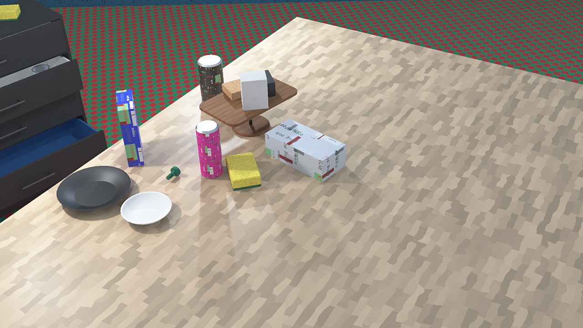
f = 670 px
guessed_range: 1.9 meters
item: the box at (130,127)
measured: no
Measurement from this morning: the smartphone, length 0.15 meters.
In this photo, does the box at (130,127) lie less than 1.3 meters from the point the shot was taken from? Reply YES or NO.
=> NO.
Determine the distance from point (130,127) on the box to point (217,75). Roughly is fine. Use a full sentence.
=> As the crow flies, point (130,127) on the box to point (217,75) is 0.3 meters.
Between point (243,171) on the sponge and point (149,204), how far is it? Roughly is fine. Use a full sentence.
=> The direct distance between point (243,171) on the sponge and point (149,204) works out to 0.2 meters.
